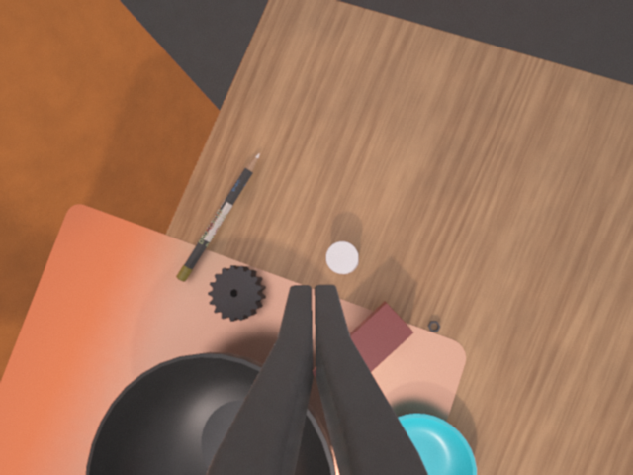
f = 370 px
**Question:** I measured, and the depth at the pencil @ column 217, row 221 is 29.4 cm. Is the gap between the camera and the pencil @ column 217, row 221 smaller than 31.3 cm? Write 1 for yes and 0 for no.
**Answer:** 1

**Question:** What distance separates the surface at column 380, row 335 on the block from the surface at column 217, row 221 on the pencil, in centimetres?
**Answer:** 15.4

